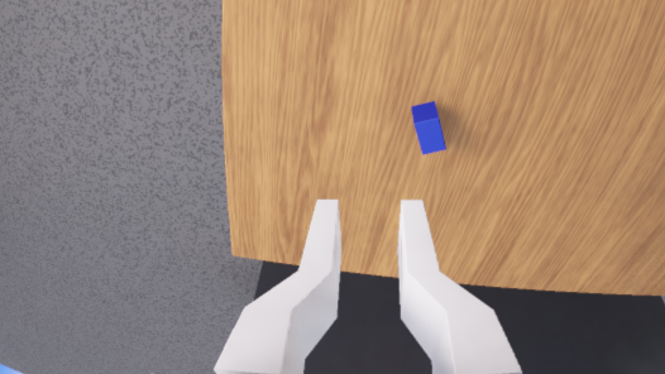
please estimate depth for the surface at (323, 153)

~375mm

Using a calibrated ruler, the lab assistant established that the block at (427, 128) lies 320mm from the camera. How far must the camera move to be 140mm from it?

180mm

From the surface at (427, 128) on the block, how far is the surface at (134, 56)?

~1287mm

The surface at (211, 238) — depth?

~1830mm

